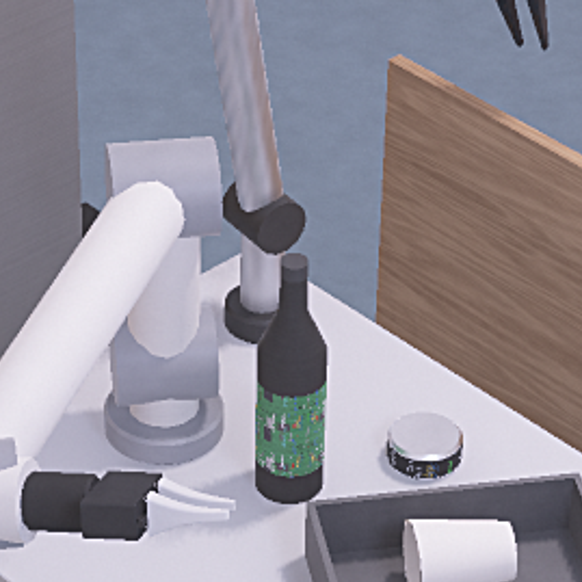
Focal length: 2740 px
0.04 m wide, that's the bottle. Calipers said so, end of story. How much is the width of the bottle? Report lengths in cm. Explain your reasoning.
Real size ≈ 4.0 cm (your figure)
No estimate is needed, so the answer is 4.0 cm.
